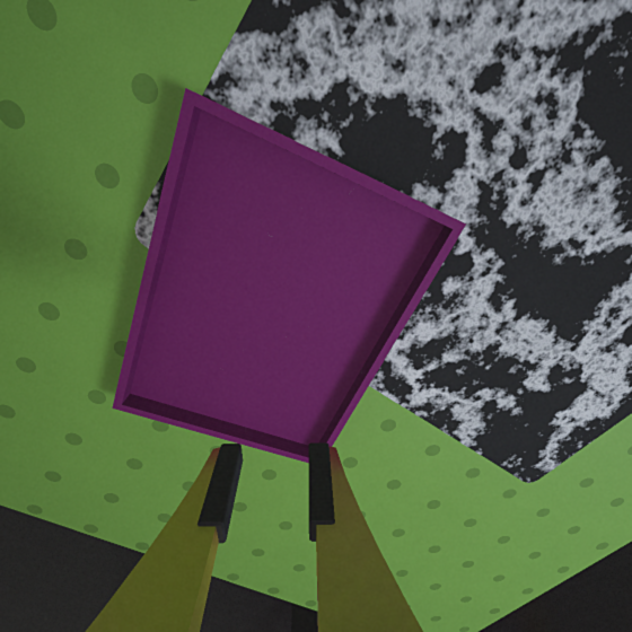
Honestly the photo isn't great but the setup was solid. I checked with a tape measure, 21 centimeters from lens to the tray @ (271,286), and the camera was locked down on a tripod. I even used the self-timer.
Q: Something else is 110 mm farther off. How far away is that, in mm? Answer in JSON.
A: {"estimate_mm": 320}
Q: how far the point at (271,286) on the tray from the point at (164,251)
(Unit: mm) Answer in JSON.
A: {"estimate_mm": 65}
